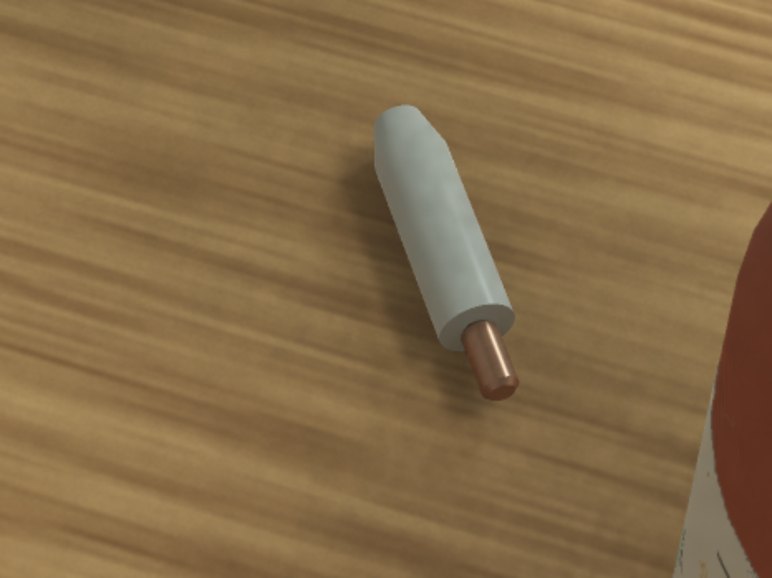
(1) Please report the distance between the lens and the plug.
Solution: 35.8 cm
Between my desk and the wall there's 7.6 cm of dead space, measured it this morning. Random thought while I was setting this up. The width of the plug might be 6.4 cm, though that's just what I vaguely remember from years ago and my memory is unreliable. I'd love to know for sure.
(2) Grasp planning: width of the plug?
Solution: 1.1 cm
